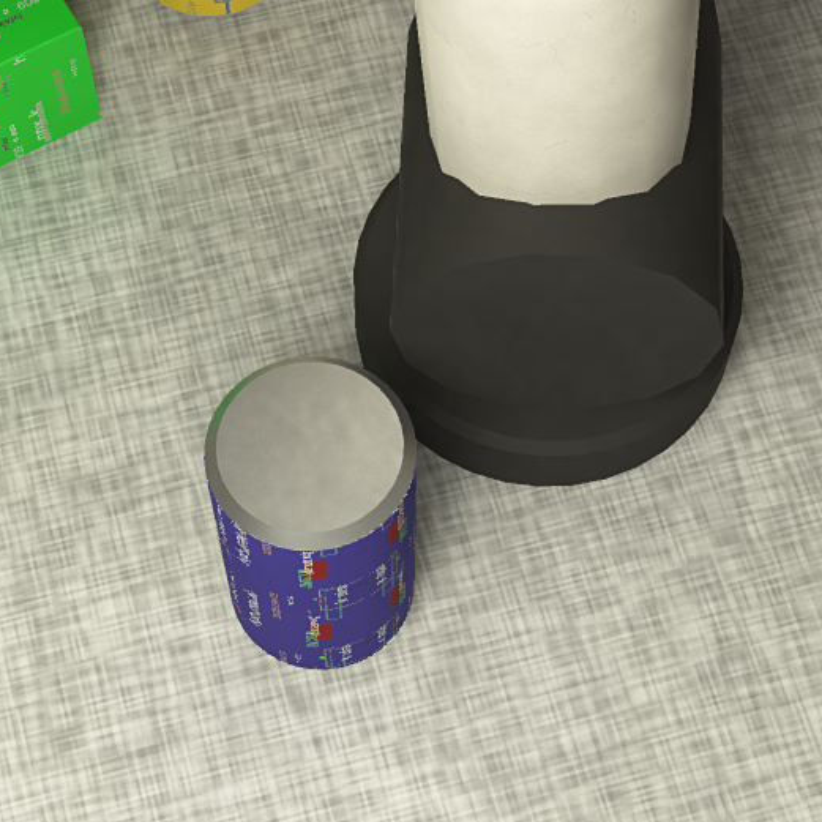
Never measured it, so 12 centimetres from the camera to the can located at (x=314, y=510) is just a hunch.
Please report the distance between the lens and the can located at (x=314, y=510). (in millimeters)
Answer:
653 millimeters.
